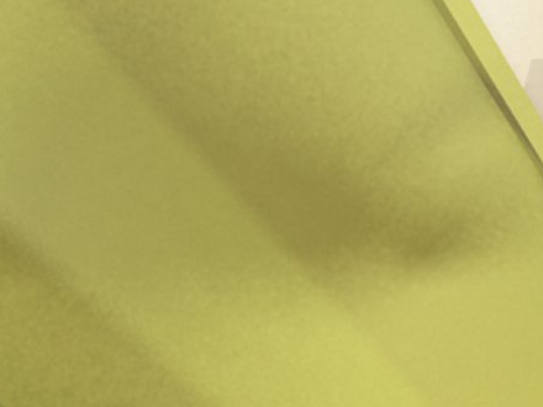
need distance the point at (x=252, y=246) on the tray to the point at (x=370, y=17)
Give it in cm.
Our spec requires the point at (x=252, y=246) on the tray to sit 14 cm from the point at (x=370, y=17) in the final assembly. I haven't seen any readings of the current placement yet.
6.5 centimeters
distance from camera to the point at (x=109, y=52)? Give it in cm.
14.9 centimeters
